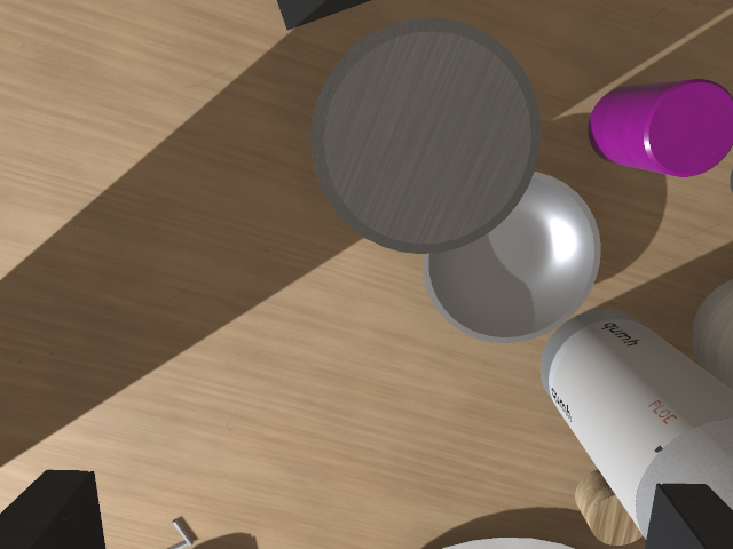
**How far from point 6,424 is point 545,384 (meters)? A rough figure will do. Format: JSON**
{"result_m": 0.3}

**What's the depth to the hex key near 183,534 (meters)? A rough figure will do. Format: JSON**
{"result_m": 0.34}

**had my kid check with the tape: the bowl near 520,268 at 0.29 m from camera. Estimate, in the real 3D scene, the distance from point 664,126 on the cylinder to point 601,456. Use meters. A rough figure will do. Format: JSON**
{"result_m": 0.13}

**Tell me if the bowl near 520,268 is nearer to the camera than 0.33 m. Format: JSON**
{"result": true}

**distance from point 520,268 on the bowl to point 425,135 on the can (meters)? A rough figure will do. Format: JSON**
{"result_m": 0.15}

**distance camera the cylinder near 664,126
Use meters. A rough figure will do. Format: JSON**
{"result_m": 0.22}

